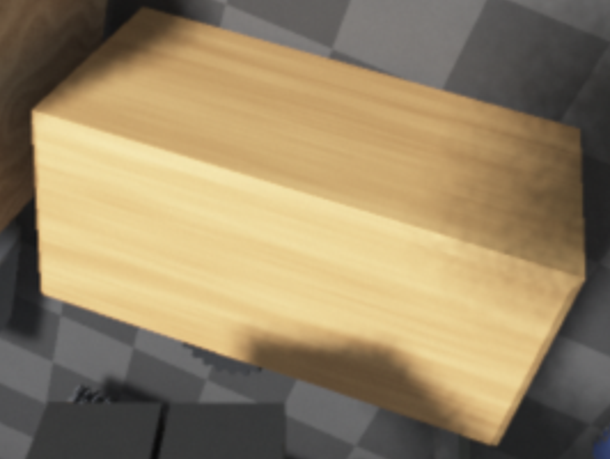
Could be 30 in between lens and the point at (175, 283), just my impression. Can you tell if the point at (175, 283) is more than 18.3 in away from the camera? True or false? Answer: False
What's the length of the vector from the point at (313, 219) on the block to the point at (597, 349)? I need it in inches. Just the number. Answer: 3.3
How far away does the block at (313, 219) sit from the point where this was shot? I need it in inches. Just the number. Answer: 4.2
